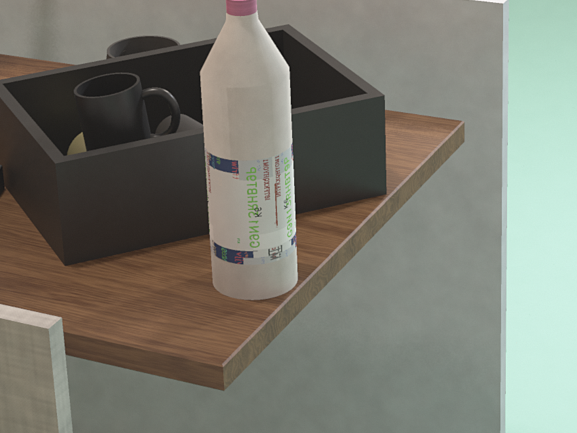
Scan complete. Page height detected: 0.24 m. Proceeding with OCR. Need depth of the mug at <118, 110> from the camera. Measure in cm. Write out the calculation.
Real size ≈ 10.4 cm
Endpoints: (79, 116), (173, 96)
Apparent size = √((173 - 79)² + (116 - 96)²) = 96 px
Focal length ≈ 1960 px
Distance = focal length × real size / apparent size = 1960 × 10.4 / 96 = 212.3 cm
